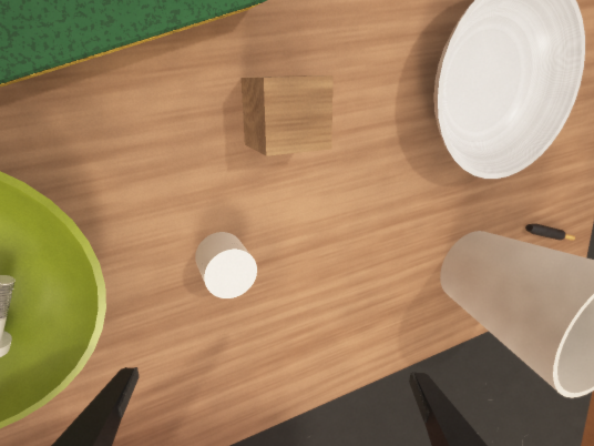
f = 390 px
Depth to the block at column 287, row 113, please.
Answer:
Approximately 16.3cm
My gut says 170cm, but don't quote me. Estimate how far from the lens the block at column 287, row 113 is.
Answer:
Approximately 16.3cm
